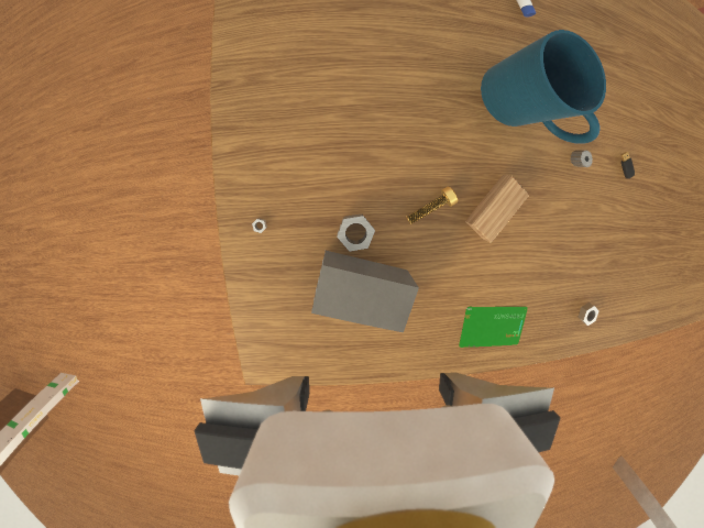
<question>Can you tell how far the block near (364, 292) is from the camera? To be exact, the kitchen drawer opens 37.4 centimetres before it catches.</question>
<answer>~28.9 centimetres.</answer>
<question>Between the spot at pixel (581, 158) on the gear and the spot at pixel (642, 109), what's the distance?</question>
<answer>~17.8 centimetres.</answer>
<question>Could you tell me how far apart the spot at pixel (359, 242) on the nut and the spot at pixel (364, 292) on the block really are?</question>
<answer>~5.5 centimetres.</answer>
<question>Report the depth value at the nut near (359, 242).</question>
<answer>~32 centimetres.</answer>
